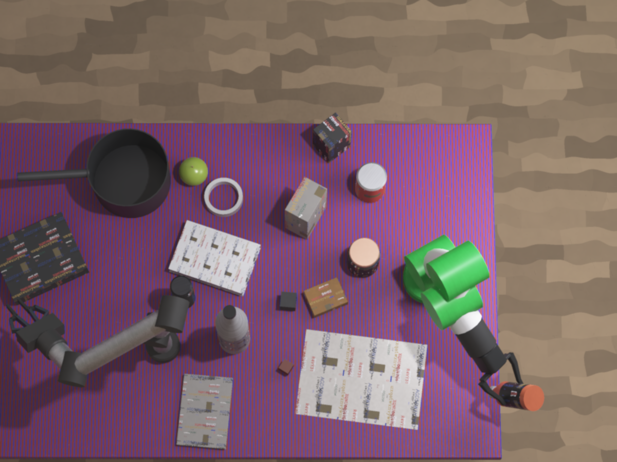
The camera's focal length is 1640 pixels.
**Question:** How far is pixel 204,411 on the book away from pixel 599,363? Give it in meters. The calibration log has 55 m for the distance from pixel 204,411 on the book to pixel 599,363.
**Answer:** About 1.4 m, going by the photo. Is 55 m a typo?

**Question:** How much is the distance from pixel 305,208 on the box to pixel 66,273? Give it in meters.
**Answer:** 0.61 m or so.

